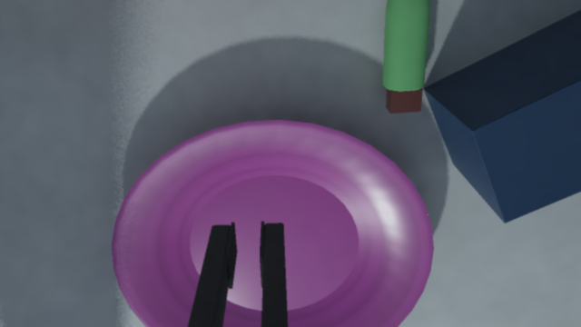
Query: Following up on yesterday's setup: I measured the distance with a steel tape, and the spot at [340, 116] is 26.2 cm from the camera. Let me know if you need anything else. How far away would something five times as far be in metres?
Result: 1.31 m
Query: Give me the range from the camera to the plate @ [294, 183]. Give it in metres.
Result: 0.277 m
